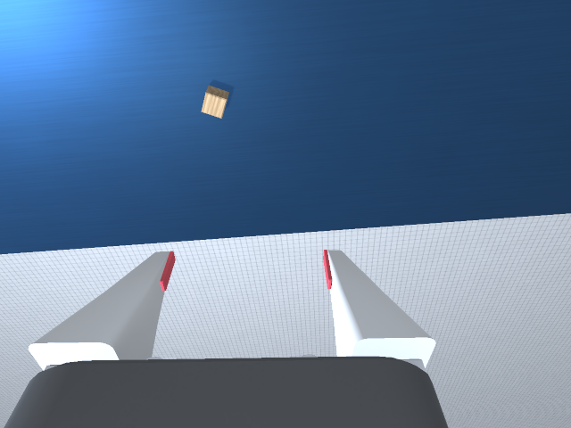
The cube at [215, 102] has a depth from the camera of 29 cm.
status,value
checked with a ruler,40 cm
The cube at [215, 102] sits 40 cm from the camera.
